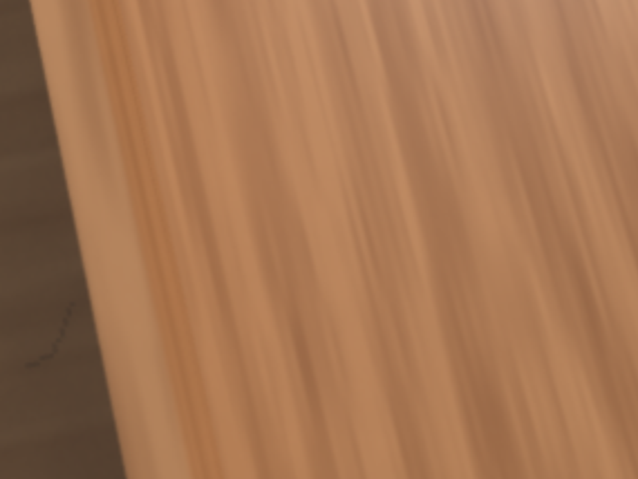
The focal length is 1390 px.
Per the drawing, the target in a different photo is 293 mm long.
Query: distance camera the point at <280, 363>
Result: Roughly 165 mm
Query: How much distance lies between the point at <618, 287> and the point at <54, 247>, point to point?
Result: Roughly 69 mm
